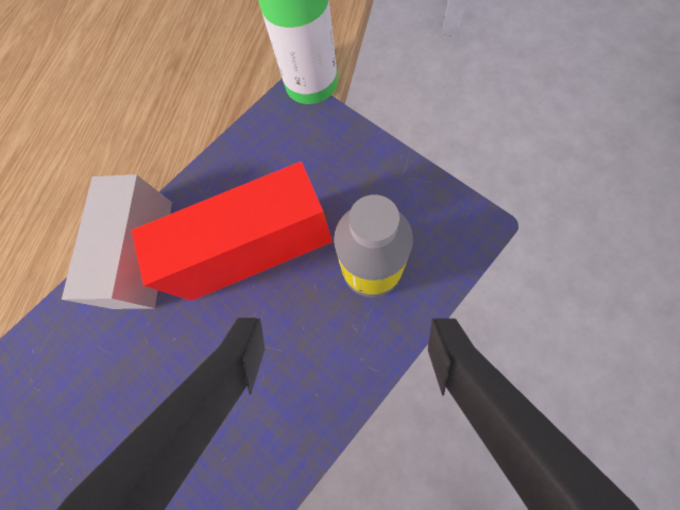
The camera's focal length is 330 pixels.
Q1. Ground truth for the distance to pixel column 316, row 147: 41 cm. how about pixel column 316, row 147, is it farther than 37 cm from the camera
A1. yep

